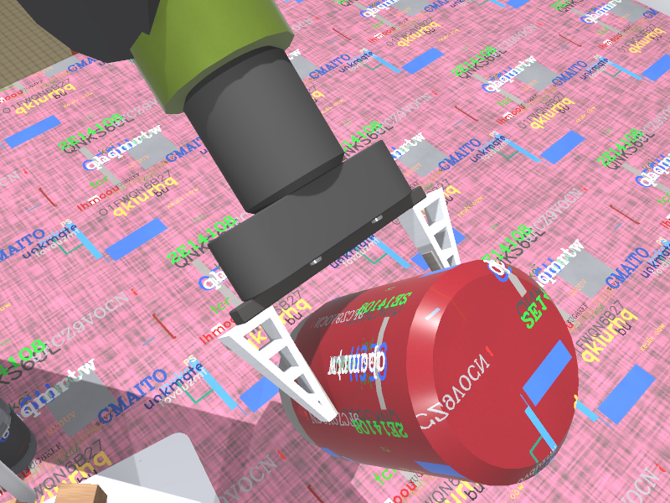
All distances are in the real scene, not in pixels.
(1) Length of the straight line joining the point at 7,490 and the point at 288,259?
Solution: Around 40 cm
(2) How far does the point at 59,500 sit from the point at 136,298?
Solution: Around 21 cm
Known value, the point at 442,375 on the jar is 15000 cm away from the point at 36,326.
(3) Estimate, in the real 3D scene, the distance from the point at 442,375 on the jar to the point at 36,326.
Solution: Roughly 54.1 cm. The 15000 cm figure must have the wrong number or unit.
